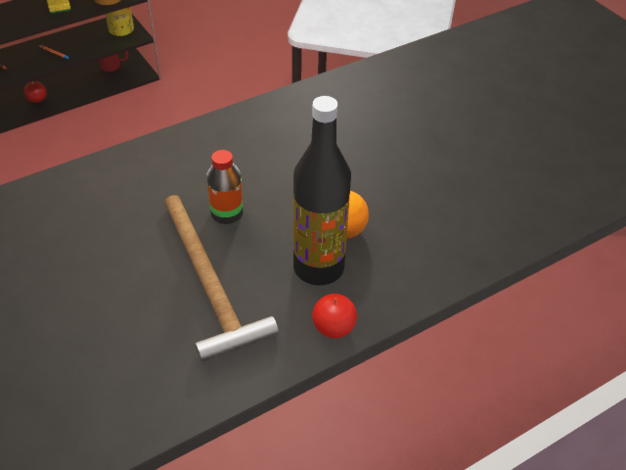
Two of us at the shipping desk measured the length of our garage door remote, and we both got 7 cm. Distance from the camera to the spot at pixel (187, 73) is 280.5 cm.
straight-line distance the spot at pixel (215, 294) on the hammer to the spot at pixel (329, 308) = 16.6 cm
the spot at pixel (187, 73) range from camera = 280.5 cm
